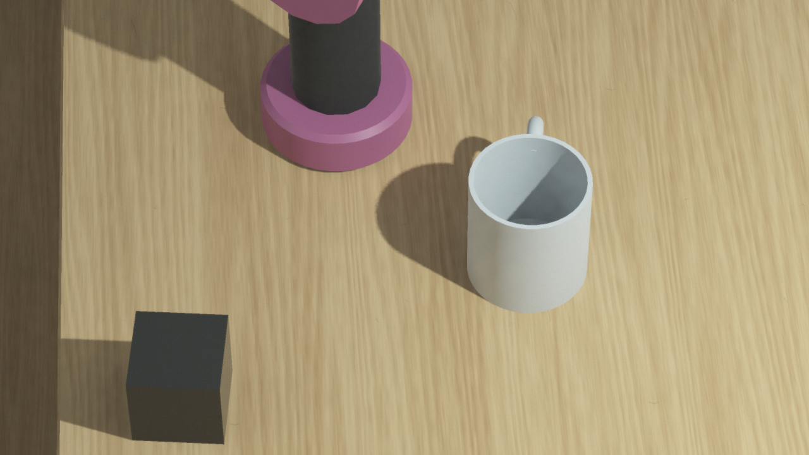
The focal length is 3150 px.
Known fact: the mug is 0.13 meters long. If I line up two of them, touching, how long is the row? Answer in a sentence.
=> Going by the figure you gave, it's 0.26 meters.
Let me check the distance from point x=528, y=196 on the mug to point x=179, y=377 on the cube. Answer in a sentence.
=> A straight line from point x=528, y=196 on the mug to point x=179, y=377 on the cube would be 0.29 meters long.
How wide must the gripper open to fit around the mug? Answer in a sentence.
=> Measured across, the mug comes to 0.08 meters.
